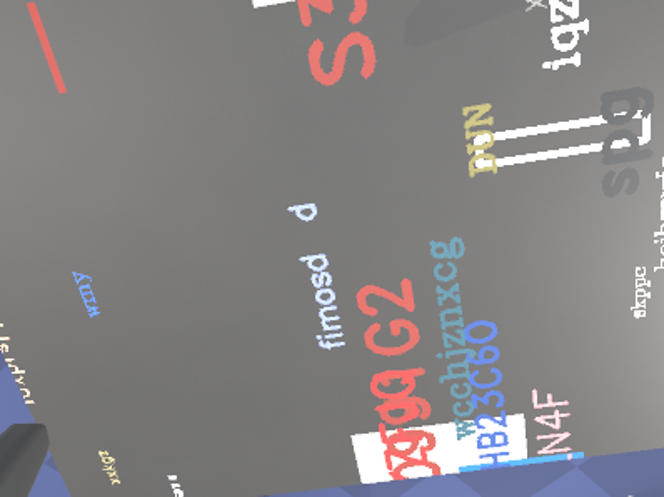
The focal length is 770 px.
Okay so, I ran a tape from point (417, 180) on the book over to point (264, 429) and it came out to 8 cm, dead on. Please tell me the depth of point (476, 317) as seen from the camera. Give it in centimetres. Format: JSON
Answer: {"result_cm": 18.3}
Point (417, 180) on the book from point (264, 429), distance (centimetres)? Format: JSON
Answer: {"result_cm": 8}
